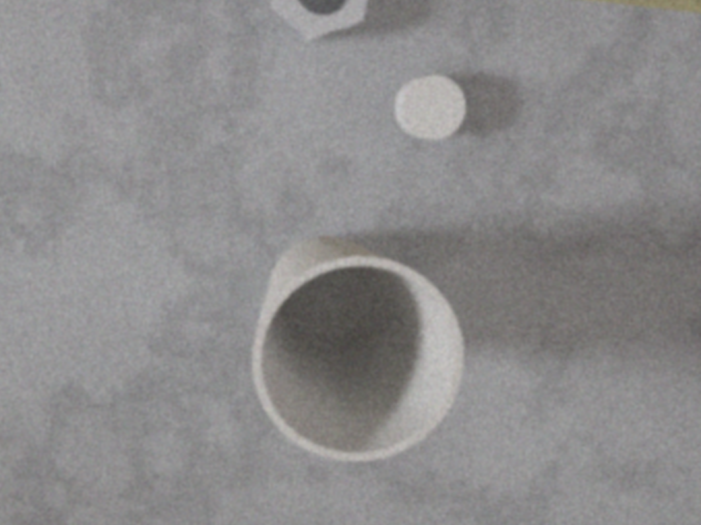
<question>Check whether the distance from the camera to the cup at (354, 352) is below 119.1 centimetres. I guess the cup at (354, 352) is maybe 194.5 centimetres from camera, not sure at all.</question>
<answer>Yes.</answer>
